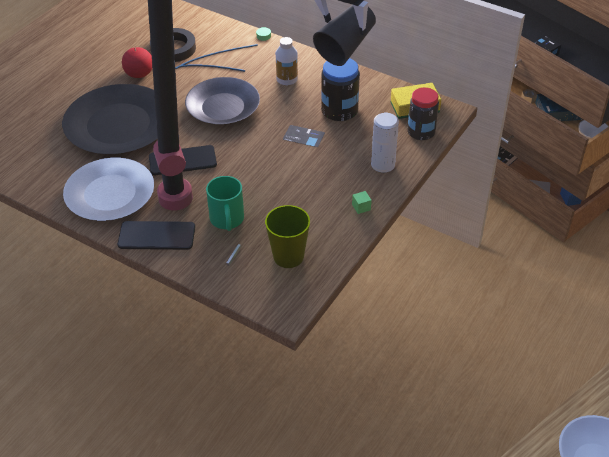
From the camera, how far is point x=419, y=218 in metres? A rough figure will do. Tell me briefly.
2.9 m, roughly.
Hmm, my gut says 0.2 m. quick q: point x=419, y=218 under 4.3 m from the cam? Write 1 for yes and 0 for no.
1
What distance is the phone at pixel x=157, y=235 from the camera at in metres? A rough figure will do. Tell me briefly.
Looks like 1.9 m.
